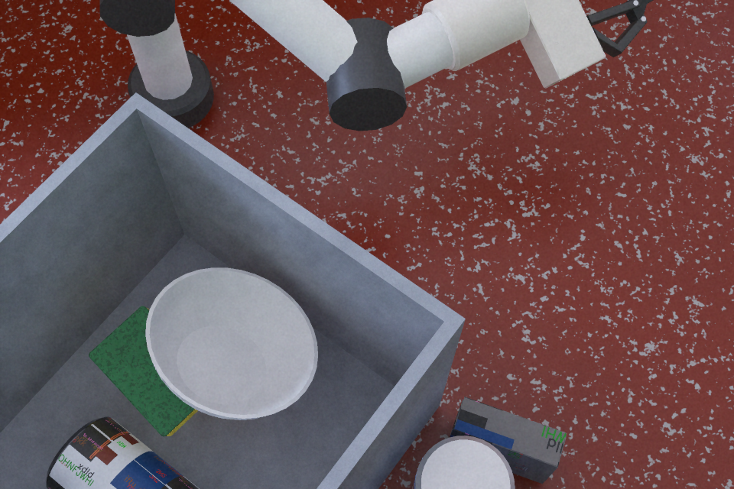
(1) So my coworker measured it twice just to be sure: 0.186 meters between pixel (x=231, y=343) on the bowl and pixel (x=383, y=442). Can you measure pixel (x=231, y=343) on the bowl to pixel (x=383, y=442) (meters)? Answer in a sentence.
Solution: It comes to 0.186 meters.
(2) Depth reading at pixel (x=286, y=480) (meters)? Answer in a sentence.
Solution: The depth is 0.837 meters.
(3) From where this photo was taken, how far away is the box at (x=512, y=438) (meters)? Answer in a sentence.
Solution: It's 0.785 meters away.
